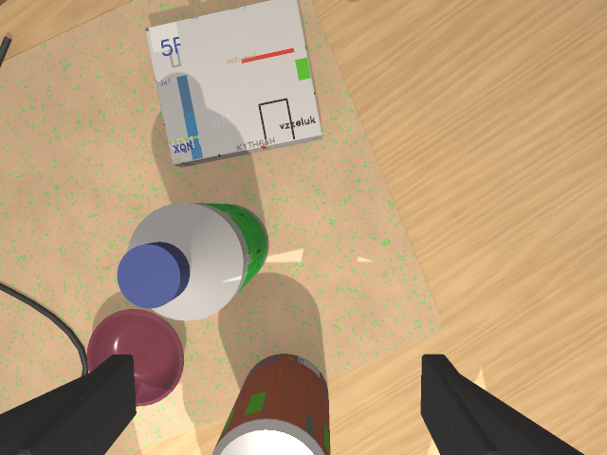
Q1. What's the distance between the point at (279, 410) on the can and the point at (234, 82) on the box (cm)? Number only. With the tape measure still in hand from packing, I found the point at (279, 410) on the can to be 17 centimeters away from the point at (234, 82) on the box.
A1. 17

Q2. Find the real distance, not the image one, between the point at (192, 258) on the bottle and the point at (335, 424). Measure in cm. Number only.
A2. 16

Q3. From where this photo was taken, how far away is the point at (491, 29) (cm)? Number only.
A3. 22

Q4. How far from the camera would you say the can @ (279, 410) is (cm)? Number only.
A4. 17

